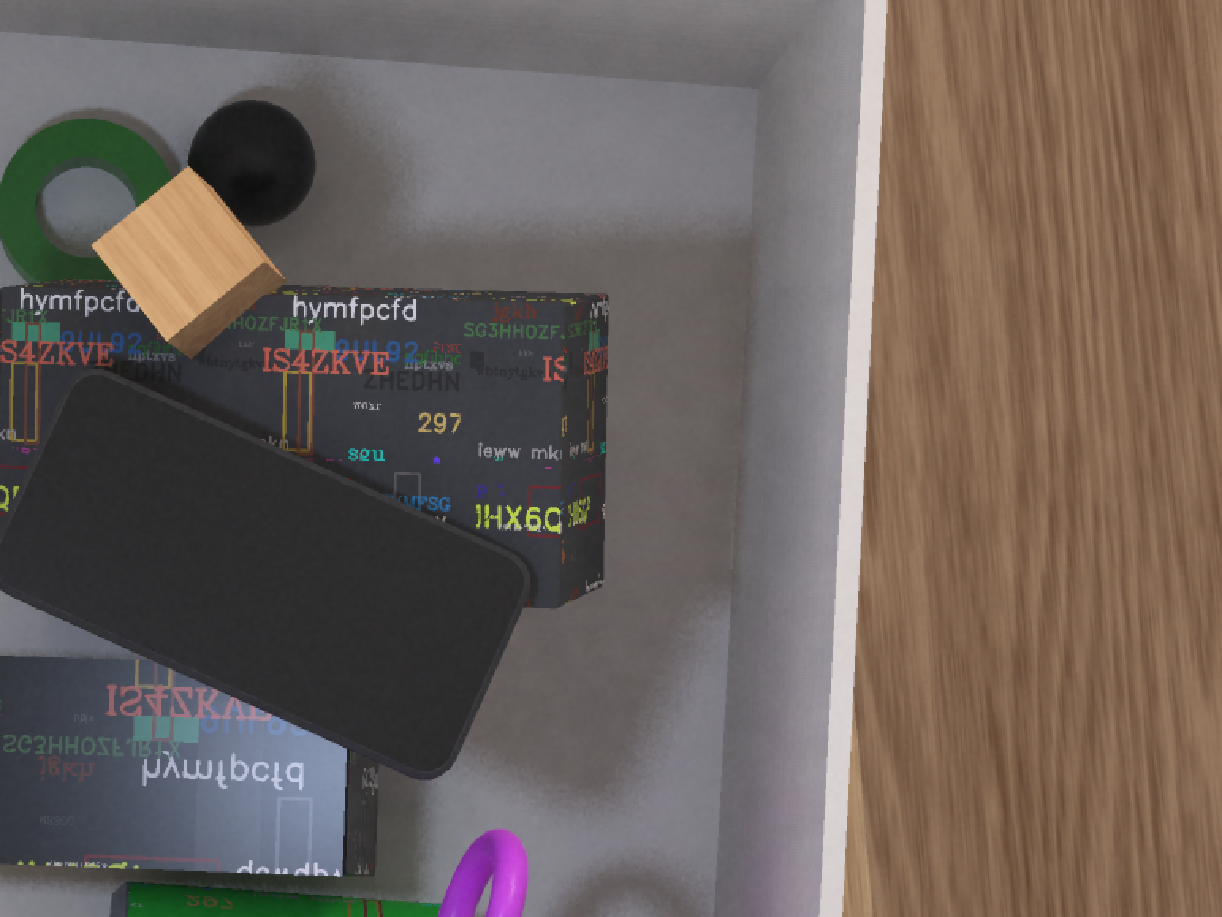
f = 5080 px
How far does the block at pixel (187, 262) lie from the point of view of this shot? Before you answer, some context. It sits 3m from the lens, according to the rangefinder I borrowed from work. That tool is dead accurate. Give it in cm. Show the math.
Distance from the camera ≈ 300.0 cm (your figure)
So the depth is 300.0 cm.
